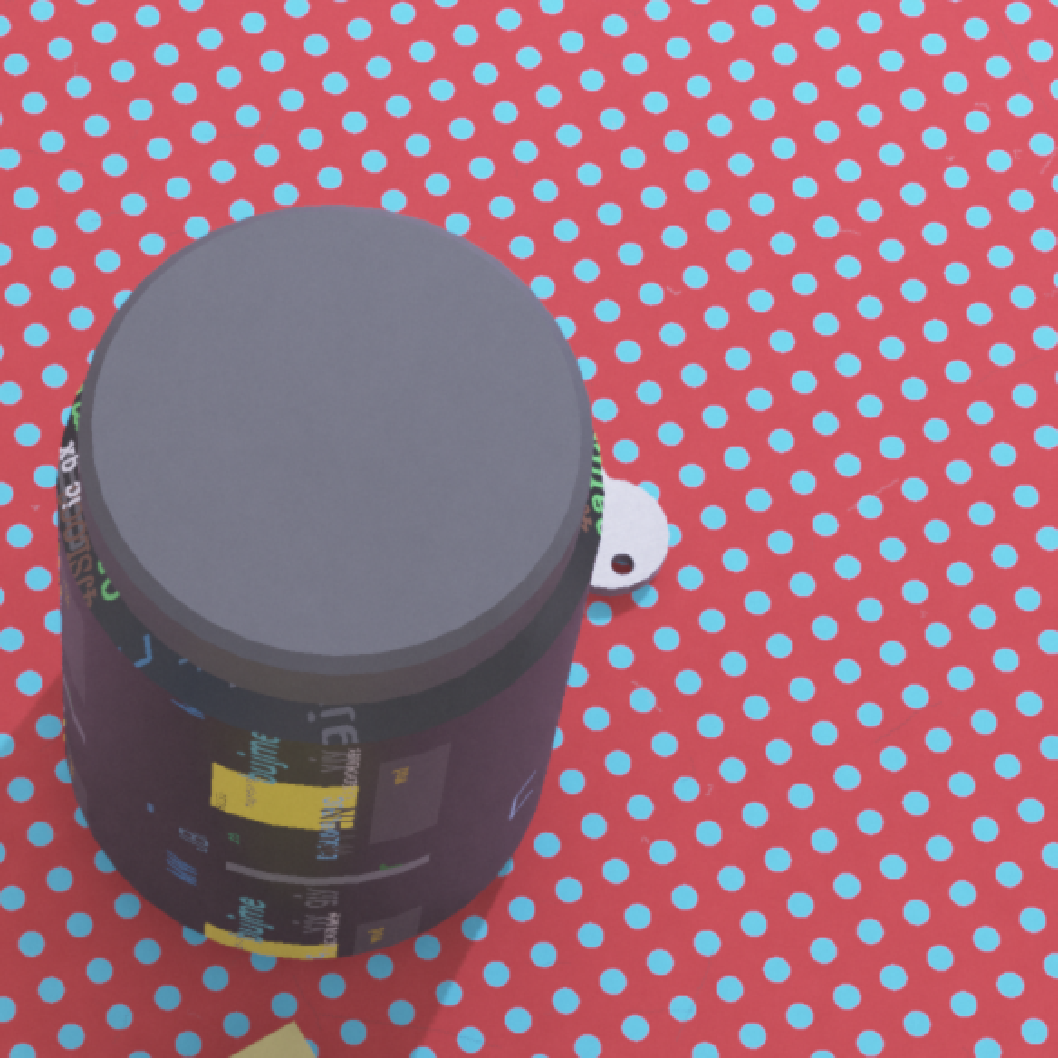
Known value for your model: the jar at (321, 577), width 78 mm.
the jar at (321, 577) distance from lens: 671 mm.
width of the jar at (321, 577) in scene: 78 mm.
